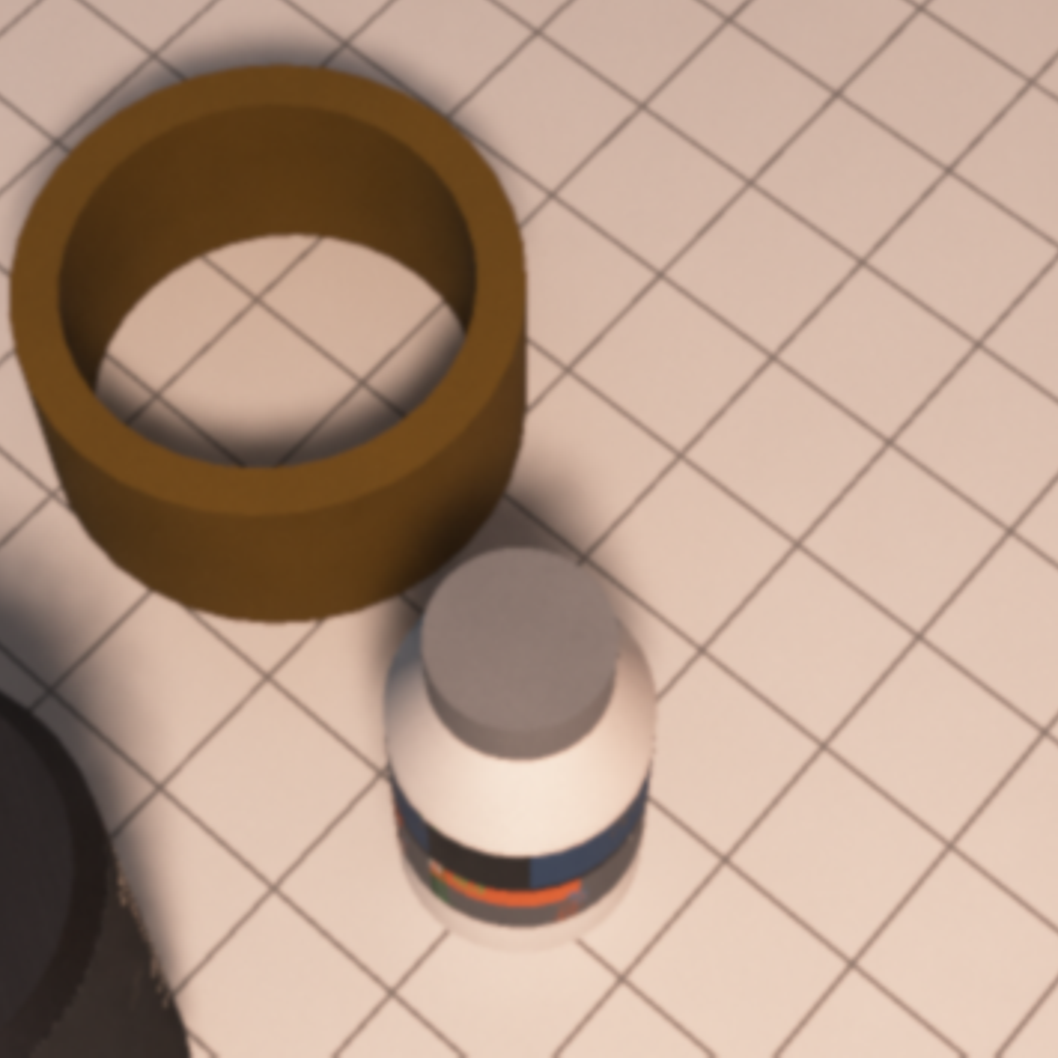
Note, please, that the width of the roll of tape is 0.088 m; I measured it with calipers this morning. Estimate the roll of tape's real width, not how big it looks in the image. 0.088 m, going by the figure you gave.
